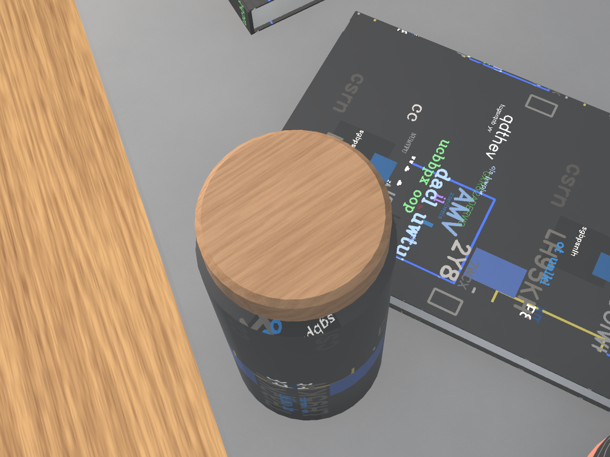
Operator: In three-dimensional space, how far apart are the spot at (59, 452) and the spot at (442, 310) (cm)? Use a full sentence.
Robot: The Euclidean distance from the spot at (59, 452) to the spot at (442, 310) measures 107.1 cm.
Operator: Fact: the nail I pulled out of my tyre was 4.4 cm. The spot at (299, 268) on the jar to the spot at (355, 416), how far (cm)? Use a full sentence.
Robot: A string stretched from the spot at (299, 268) on the jar to the spot at (355, 416) would measure 14.1 cm.
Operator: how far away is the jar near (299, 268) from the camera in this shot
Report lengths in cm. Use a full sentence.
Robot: The z-distance from the camera to the jar near (299, 268) is 24.8 cm.
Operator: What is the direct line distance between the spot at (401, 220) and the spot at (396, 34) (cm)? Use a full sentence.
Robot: As the crow flies, the spot at (401, 220) to the spot at (396, 34) is 9.9 cm.
